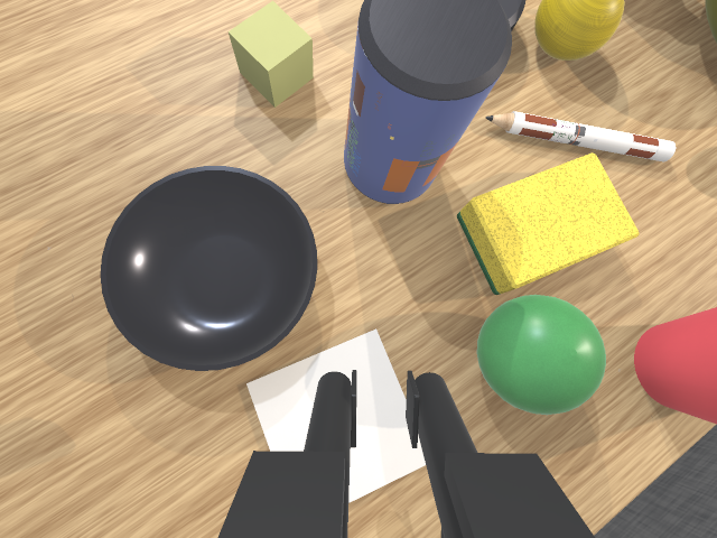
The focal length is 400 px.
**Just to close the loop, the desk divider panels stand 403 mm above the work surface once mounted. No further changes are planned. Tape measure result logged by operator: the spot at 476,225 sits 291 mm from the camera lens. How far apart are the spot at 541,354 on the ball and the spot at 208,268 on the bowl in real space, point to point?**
Straight line: 226 mm.

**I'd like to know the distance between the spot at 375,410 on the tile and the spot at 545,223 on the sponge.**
It comes to 179 mm.

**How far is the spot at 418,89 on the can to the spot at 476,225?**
Straight line: 134 mm.

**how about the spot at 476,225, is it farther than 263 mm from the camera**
yep

